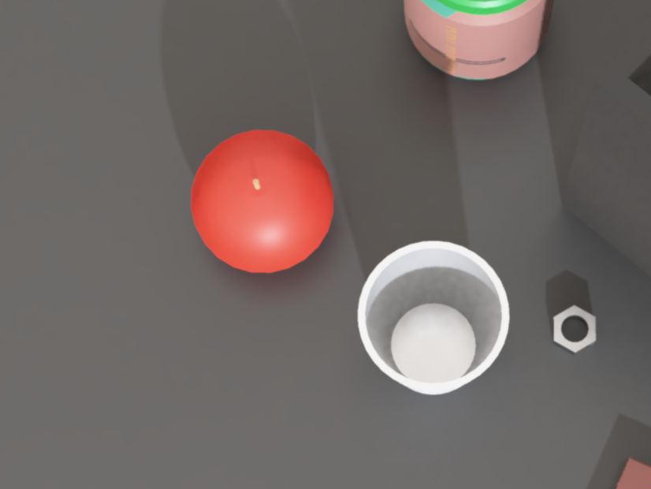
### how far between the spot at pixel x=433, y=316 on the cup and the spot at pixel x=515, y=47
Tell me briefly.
About 5.2 inches, straight-line.

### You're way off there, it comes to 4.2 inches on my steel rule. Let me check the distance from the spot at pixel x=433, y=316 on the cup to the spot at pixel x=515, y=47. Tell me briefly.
The stated value is 4.2 inches.

